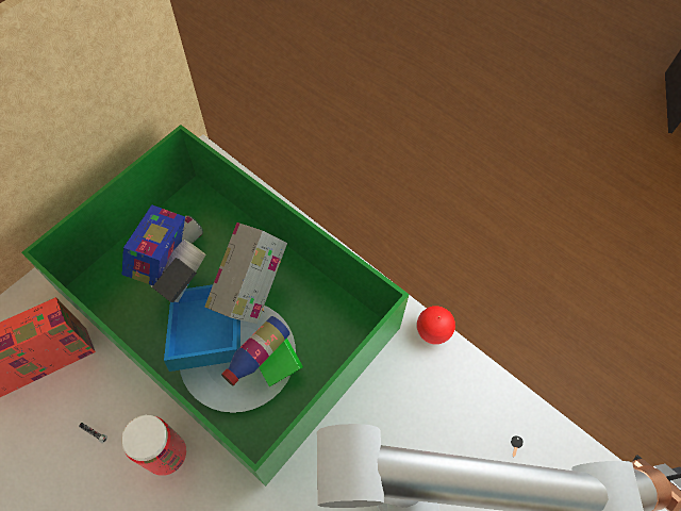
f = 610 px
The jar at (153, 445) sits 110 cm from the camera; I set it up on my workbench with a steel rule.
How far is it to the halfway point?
55 cm
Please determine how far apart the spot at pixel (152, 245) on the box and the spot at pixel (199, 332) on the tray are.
approximately 21.8 cm
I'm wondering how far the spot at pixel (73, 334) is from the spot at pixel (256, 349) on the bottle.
approximately 38.5 cm
